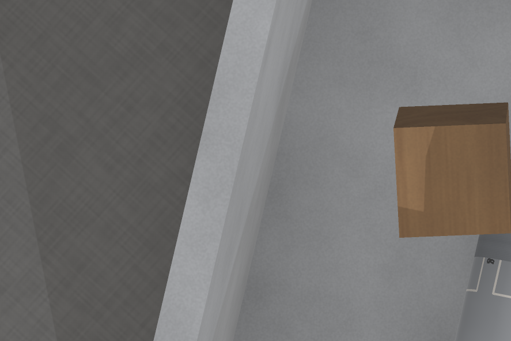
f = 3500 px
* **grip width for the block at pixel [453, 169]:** 0.03 metres
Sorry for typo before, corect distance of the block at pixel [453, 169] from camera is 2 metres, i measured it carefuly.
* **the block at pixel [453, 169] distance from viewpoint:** 2 metres
